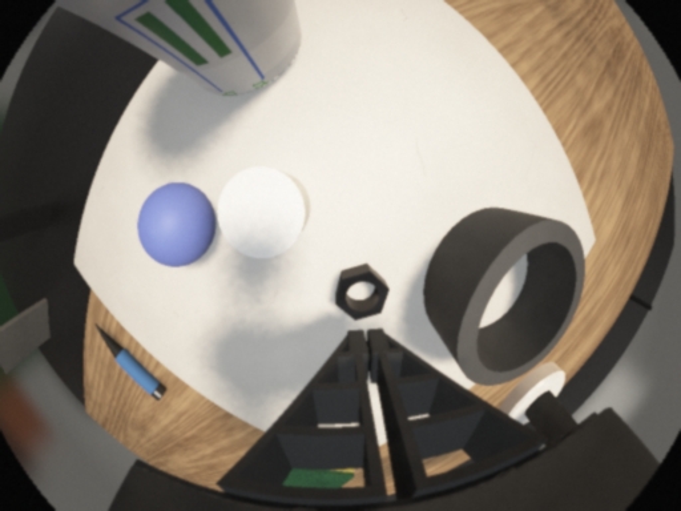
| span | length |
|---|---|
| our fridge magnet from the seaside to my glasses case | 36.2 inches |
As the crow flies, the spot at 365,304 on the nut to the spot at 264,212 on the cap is 2.9 inches.
